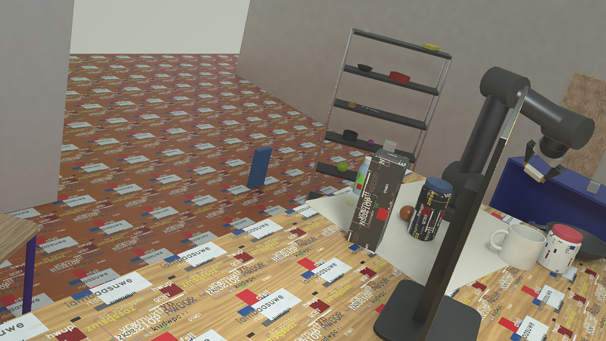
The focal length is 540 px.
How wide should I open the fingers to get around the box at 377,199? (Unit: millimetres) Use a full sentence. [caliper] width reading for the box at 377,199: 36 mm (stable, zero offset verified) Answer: Width-wise, the box at 377,199 comes in at 36 mm.
